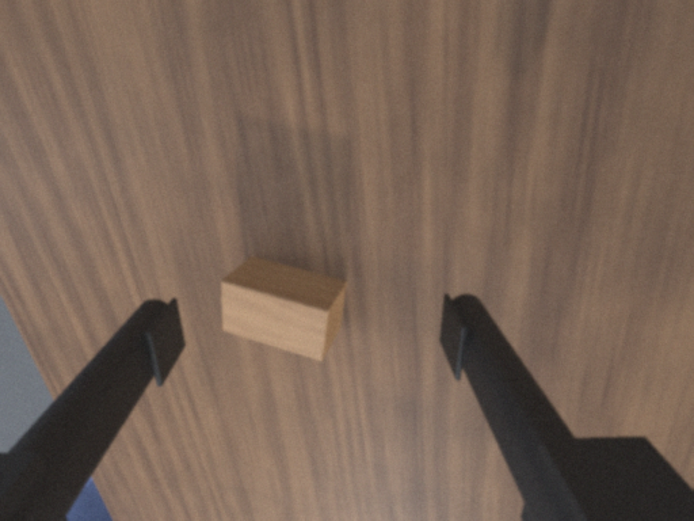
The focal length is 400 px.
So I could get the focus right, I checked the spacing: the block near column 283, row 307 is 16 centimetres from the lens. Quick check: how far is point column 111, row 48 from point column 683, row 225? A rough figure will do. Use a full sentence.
From point column 111, row 48 to point column 683, row 225 it is 22 centimetres.

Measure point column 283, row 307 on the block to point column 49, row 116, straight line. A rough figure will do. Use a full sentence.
Measured point to point, point column 283, row 307 on the block and point column 49, row 116 are 15 centimetres apart.

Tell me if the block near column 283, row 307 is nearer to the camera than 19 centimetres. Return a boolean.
True

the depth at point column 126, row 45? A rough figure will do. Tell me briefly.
The depth of point column 126, row 45 is 16 centimetres.

